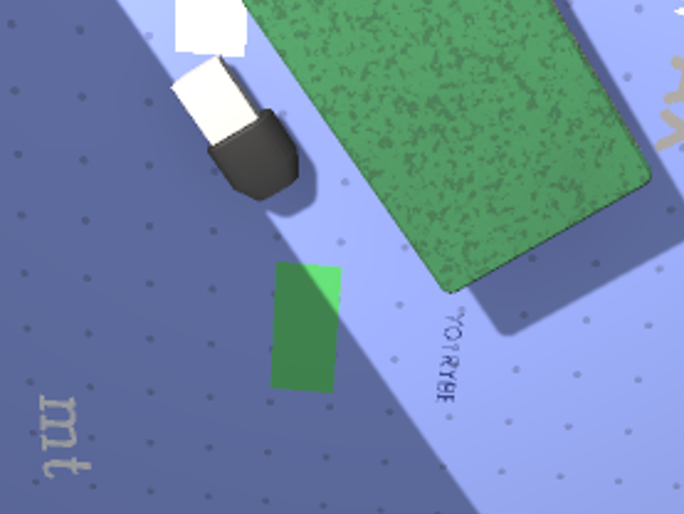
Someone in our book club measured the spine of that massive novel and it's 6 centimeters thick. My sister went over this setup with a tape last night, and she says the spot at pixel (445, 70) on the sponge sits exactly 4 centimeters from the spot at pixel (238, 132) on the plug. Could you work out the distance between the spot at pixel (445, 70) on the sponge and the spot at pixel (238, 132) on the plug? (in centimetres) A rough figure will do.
4 centimeters

